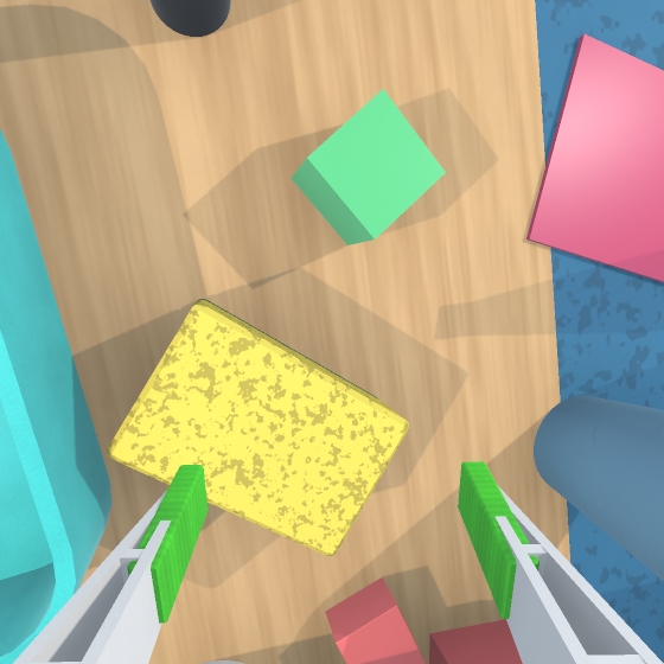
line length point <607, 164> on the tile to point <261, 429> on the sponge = 203 mm
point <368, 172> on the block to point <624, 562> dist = 254 mm
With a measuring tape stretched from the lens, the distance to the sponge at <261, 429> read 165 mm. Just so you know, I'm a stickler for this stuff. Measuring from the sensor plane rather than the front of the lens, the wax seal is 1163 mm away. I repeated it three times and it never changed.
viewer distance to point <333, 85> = 195 mm
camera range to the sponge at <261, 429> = 165 mm
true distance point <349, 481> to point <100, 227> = 134 mm
